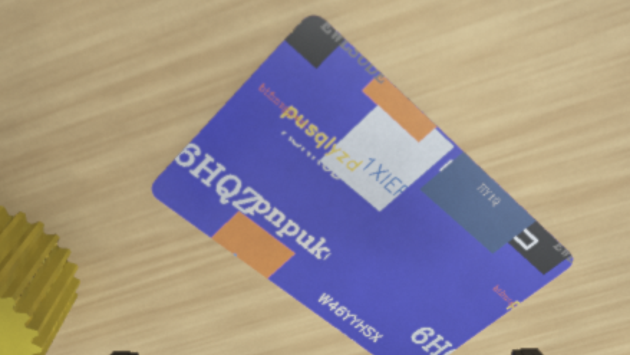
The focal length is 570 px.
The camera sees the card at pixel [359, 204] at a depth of 12.8 centimetres.
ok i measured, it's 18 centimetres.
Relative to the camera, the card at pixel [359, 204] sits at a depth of 18 centimetres.
